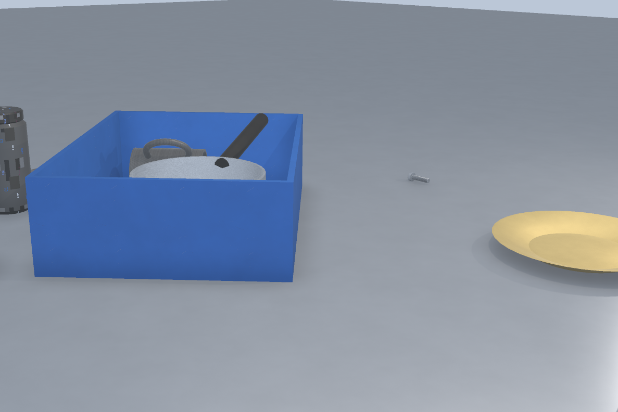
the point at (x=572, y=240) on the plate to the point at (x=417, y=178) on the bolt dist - 0.329 metres.
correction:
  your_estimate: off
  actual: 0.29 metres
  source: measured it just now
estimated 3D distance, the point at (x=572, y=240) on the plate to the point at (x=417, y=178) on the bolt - 0.29 metres.
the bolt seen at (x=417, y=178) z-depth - 1.163 metres.
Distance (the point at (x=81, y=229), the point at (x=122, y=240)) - 0.042 metres.
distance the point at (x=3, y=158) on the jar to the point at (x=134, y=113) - 0.201 metres.
